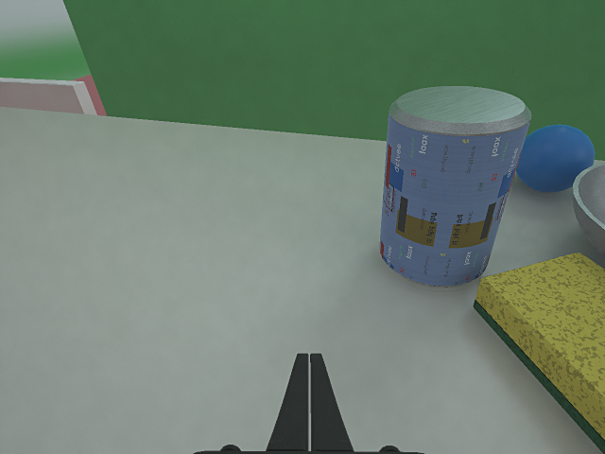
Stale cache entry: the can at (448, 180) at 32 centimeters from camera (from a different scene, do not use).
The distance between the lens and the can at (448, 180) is 19.1 centimeters.
